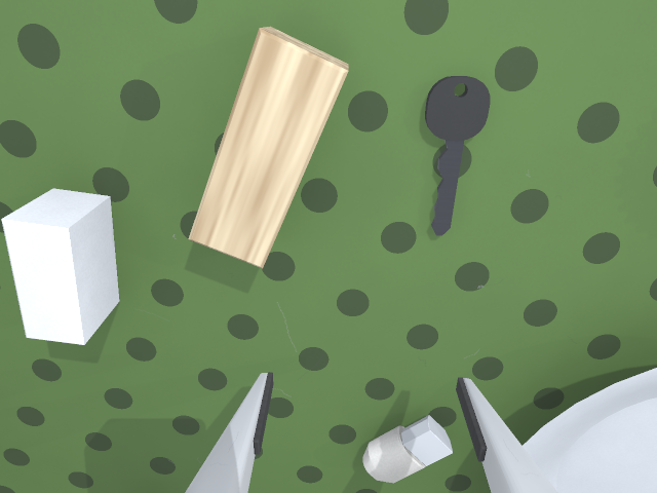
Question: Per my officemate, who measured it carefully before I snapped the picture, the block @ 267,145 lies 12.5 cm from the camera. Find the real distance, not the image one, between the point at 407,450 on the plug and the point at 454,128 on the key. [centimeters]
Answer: 13

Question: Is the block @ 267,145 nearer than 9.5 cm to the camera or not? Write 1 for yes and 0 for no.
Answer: 0

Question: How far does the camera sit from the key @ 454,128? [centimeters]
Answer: 13.8

